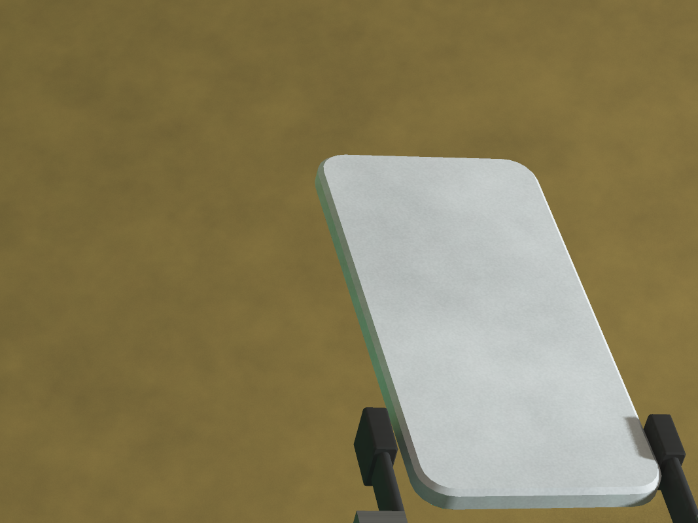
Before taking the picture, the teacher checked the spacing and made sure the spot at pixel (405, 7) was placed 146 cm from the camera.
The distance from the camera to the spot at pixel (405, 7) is 146 cm.
